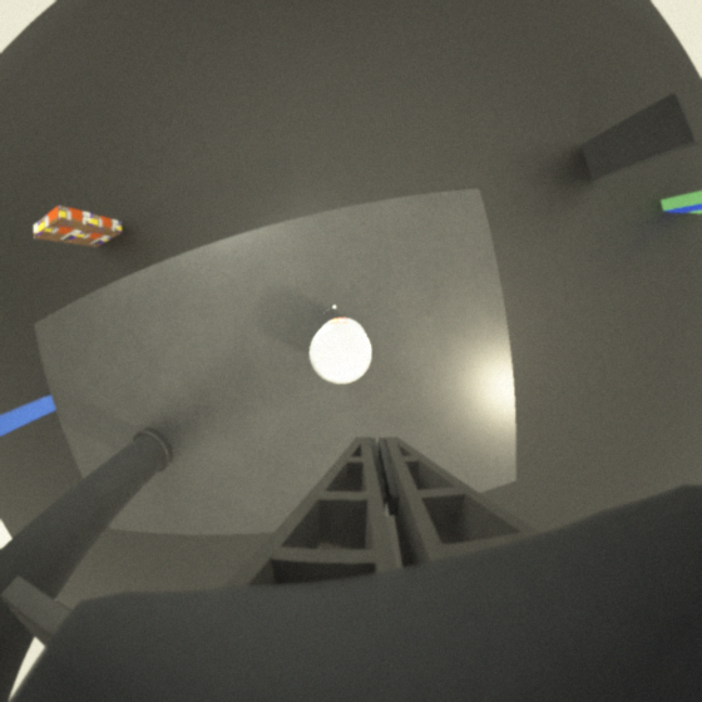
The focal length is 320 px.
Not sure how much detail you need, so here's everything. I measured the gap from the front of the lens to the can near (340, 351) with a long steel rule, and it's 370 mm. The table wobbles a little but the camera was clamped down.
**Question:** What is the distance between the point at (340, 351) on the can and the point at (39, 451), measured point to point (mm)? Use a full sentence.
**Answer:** The distance from the point at (340, 351) on the can to the point at (39, 451) is 2592 mm.

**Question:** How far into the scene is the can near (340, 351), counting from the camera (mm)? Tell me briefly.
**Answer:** The camera depth at the can near (340, 351) is 370 mm.

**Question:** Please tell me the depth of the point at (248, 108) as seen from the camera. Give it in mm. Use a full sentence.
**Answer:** The distance between the lens and the point at (248, 108) is 1105 mm.

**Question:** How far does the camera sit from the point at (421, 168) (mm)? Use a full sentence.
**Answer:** In camera coordinates, the point at (421, 168) has a depth of 1168 mm.

